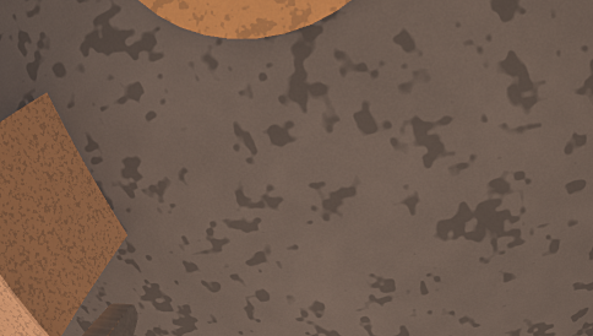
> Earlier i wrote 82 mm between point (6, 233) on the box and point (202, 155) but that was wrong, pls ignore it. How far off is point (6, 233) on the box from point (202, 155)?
~72 mm.
